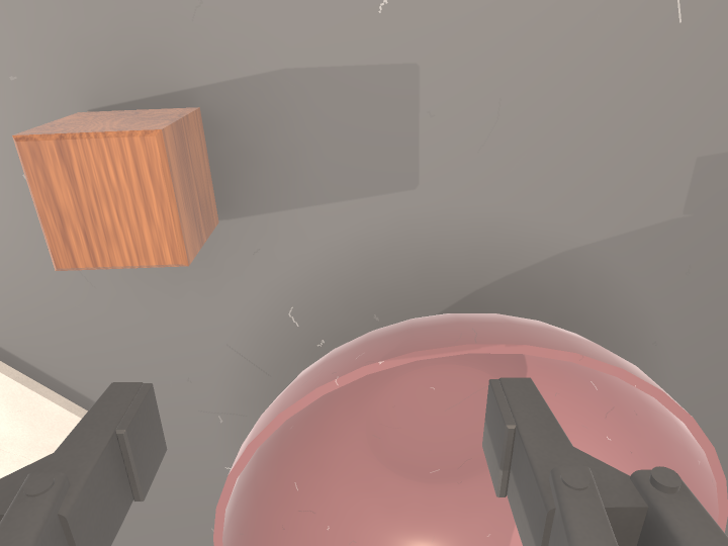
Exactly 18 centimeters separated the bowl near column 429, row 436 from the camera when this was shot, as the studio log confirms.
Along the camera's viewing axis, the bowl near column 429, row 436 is 18 centimeters out.
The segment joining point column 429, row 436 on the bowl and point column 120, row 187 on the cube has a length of 12 centimeters.
